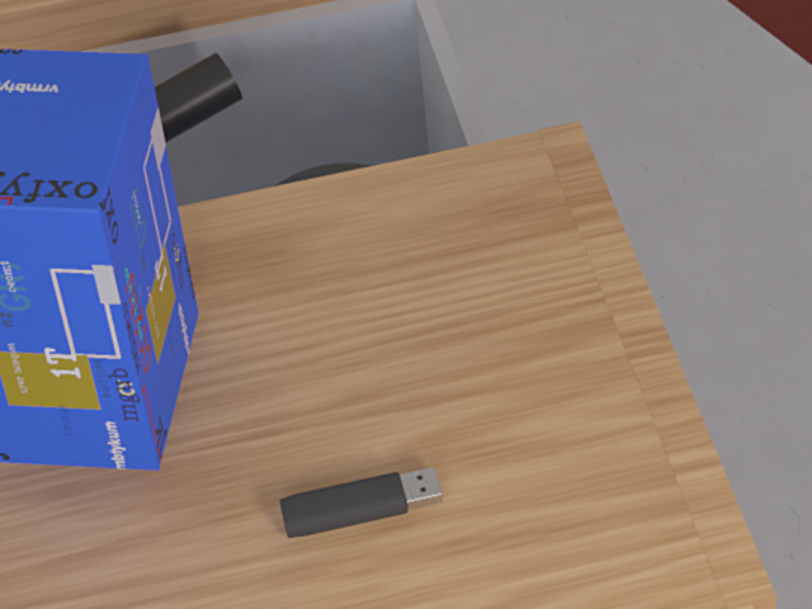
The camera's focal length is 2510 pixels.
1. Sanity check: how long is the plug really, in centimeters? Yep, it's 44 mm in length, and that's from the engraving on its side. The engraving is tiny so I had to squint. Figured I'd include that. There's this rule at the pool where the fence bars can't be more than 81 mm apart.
4.4 cm.
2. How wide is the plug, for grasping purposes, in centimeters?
Roughly 1.2 cm.
